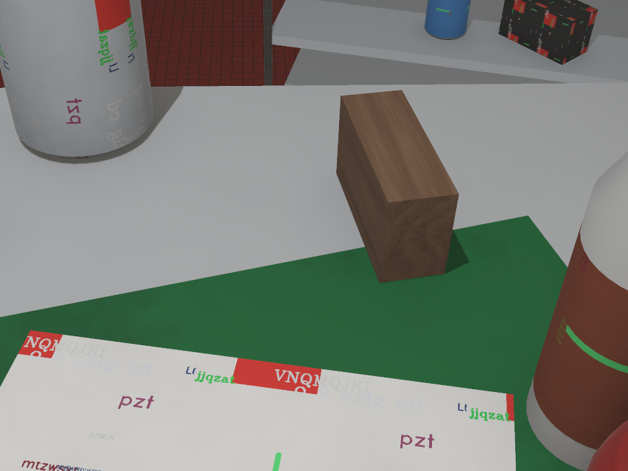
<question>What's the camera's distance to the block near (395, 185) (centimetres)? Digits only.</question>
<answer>37.6</answer>
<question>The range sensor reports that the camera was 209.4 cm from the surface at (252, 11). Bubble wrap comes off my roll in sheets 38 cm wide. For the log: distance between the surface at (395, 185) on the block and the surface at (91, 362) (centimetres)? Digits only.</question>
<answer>15.2</answer>
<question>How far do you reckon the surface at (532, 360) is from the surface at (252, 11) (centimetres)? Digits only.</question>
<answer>184.7</answer>
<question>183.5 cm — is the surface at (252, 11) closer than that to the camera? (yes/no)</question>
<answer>No.</answer>
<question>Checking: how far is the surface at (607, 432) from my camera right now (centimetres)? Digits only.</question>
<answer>30.8</answer>
